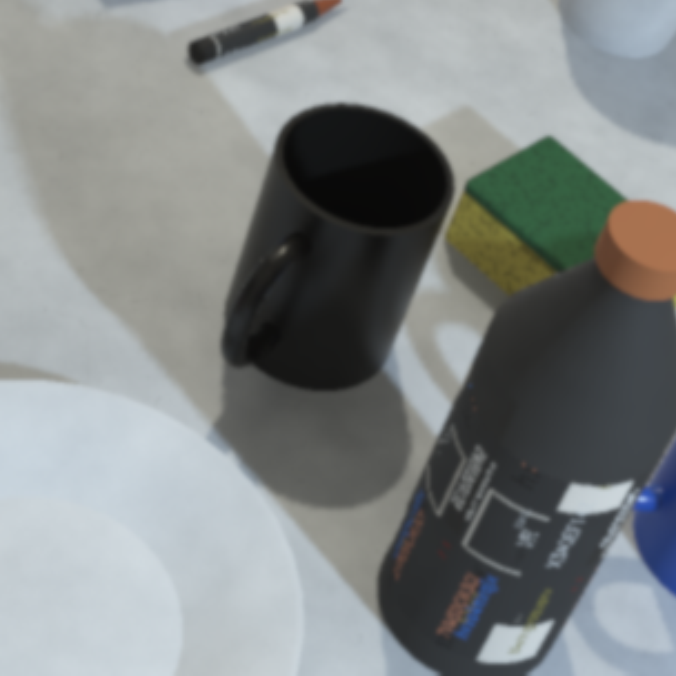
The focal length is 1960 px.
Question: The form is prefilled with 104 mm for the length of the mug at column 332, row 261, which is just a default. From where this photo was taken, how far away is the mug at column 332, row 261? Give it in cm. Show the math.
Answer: Physical size ~ 11.4 cm
Endpoints: (292, 386), (383, 112)
Size in pixels = sqrt((383 - 292)**2 + (386 - 112)**2) = 289 px
Depth = focal length * physical size / size in pixels = 1960 * 11.4 / 289 = 77.3 cm
